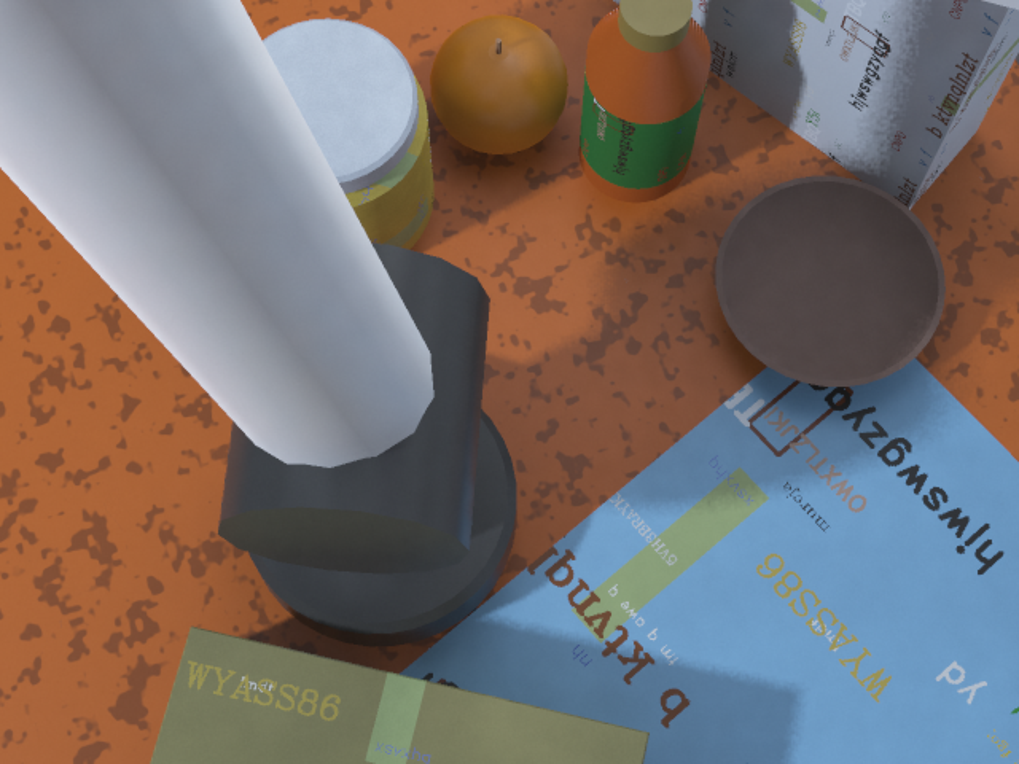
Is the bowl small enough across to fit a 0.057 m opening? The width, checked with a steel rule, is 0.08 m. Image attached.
No.
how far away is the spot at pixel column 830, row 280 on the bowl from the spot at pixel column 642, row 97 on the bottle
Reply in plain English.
I get 0.107 m.
